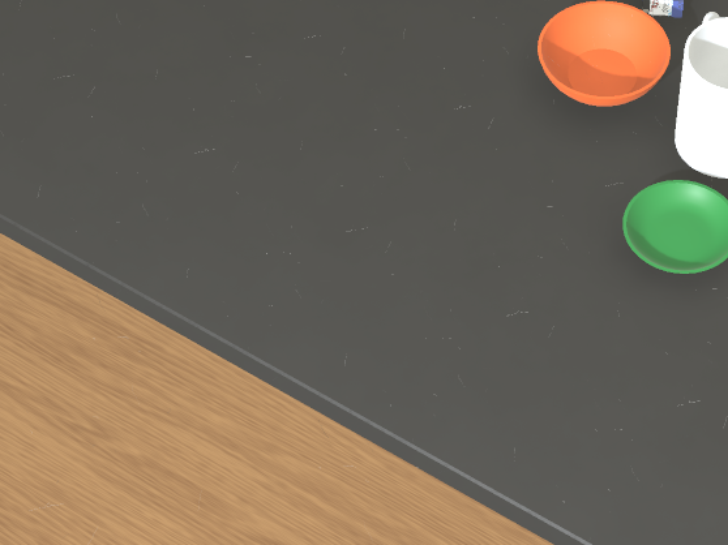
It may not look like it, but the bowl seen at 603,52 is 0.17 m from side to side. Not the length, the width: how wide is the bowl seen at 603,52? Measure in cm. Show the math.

Actual size ≈ 17.0 cm (given)
There's nothing to calculate: the width is 17.0 cm.
